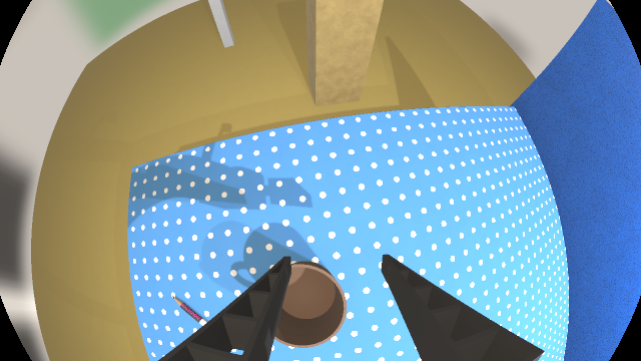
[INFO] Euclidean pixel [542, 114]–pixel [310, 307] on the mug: 71.5 cm.
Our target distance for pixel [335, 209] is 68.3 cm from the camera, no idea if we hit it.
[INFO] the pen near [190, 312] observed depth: 24.1 cm.
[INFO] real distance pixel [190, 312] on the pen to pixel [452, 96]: 221.3 cm.
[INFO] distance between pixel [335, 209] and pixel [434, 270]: 19 cm.
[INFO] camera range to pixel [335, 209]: 31.5 cm.
